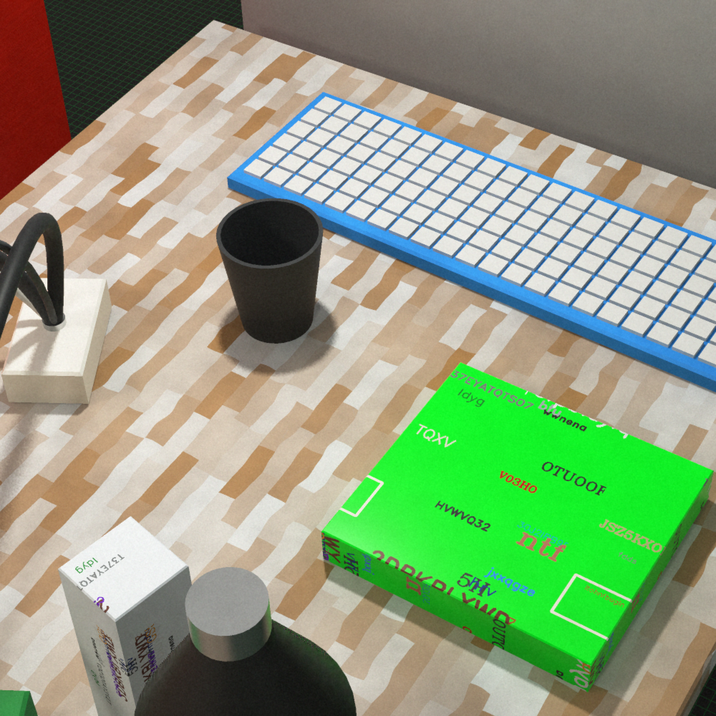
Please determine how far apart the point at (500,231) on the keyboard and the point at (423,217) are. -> 5.8cm.
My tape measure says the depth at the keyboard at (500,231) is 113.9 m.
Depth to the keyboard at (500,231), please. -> About 113.9cm, going by the photo. Is 113.9 m a typo?
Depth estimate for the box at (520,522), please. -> 93.5cm.
